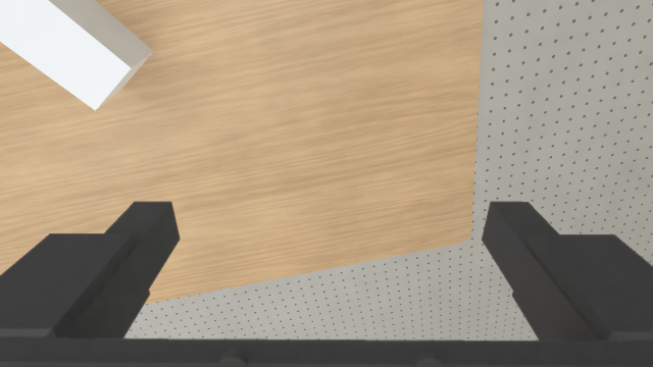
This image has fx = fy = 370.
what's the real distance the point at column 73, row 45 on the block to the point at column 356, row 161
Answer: Straight-line distance, the point at column 73, row 45 on the block to the point at column 356, row 161: 187 mm.
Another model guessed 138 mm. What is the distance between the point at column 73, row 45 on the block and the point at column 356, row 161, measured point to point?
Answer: The 3D distance between the point at column 73, row 45 on the block and the point at column 356, row 161 comes to 187 mm.
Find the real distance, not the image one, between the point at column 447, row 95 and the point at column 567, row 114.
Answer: Measured point to point, the point at column 447, row 95 and the point at column 567, row 114 are 99 mm apart.
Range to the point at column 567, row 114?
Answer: The point at column 567, row 114 has a depth from the camera of 276 mm.
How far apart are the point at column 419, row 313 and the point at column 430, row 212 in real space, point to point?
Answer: Straight-line distance, the point at column 419, row 313 to the point at column 430, row 212: 137 mm.
